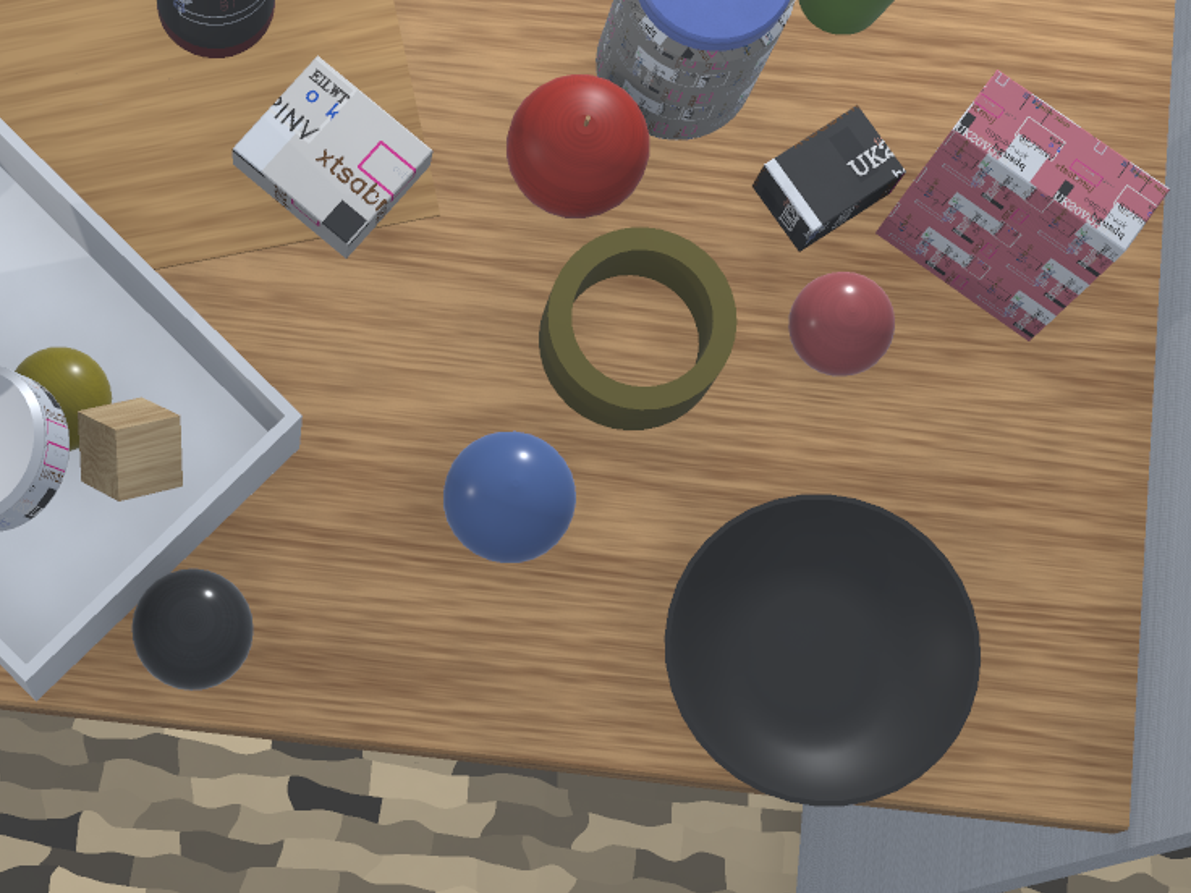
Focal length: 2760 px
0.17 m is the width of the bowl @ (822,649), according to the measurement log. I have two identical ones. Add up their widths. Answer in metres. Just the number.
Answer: 0.34
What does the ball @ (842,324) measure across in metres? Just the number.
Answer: 0.06
